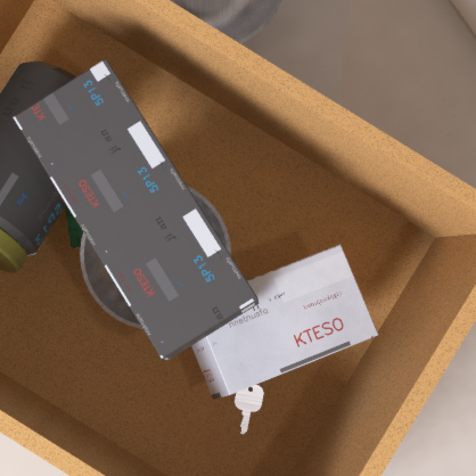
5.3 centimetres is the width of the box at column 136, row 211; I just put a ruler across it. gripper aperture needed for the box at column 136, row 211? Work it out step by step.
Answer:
Actual size = 5.3 cm (given)
No estimate is needed, so the answer is 5.3 cm.
